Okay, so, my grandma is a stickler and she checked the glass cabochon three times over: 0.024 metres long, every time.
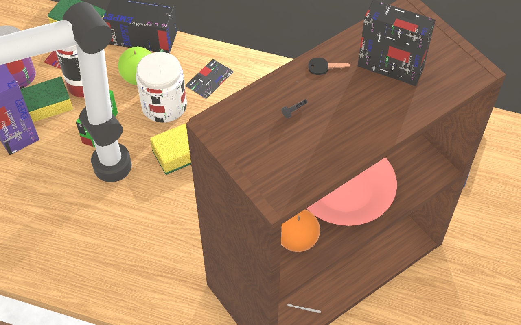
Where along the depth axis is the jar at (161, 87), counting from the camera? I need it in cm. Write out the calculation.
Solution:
Actual span ~ 13.3 cm
Edges: (154, 52), (168, 121)
Apparent span = sqrt((168 - 154)**2 + (121 - 52)**2) = 70 px
Focal length ~ 840 px
Distance from the camera = focal length * actual span / apparent span = 840 * 13.3 / 70 = 159.6 cm
